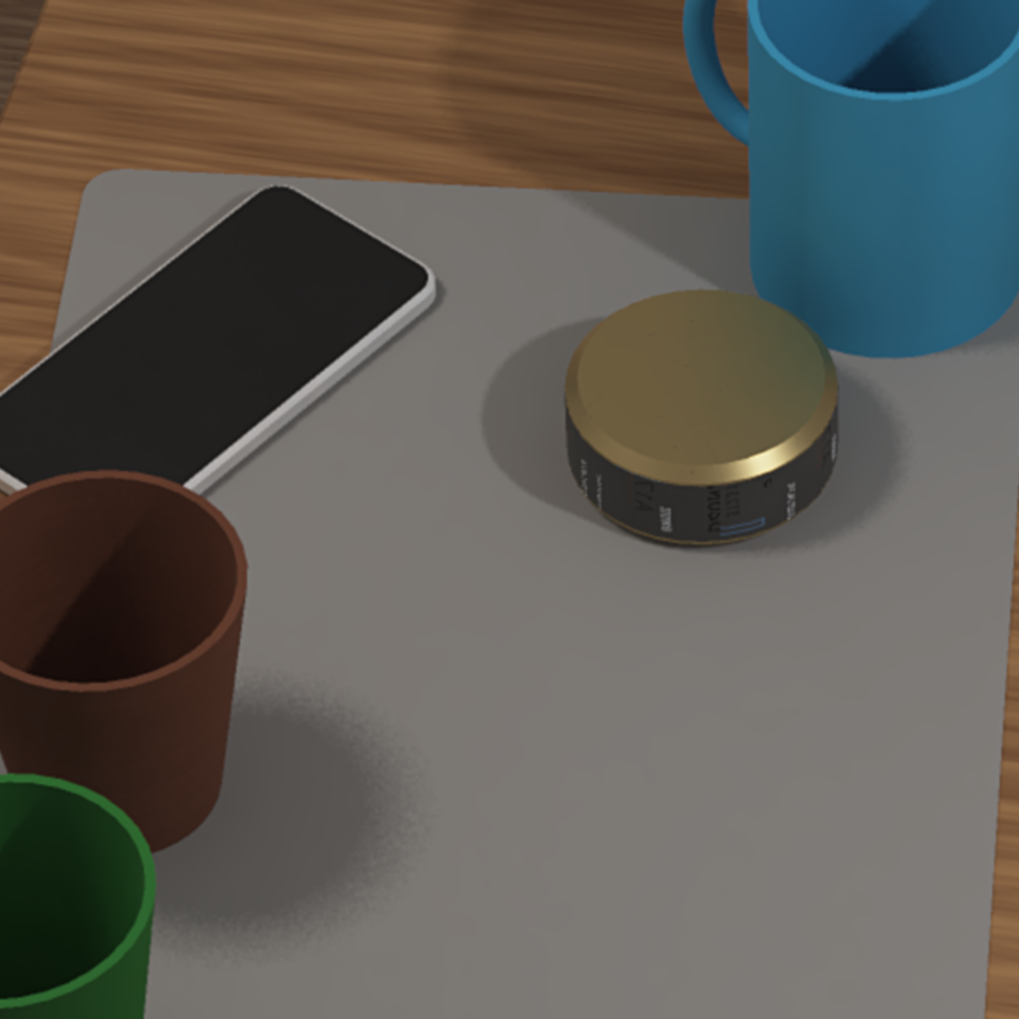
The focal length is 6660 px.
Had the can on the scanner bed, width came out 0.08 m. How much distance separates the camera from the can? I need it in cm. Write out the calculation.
Real size = 8.0 cm (from the question)
Opposite edges: (566, 417), (836, 417)
Apparent size = 836 - 566 = 270 px
Distance = focal length · real size / apparent size = 6660 · 8.0 / 270 = 197.3 cm
